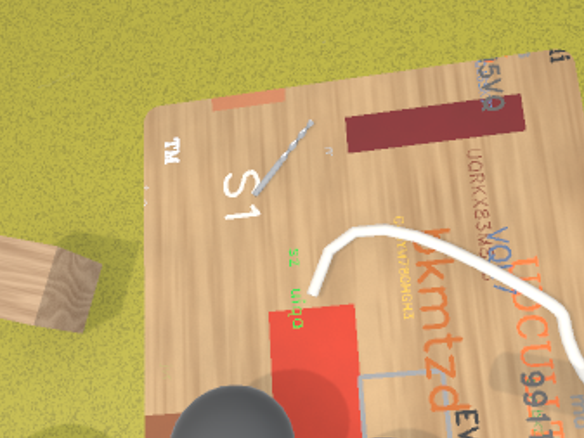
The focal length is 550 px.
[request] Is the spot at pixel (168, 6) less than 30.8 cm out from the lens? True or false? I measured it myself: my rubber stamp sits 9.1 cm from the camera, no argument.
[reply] false
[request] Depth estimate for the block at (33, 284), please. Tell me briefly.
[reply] Approximately 28.1 cm.
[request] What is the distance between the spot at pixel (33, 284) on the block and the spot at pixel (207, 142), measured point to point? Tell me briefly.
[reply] They're about 11.9 cm apart.
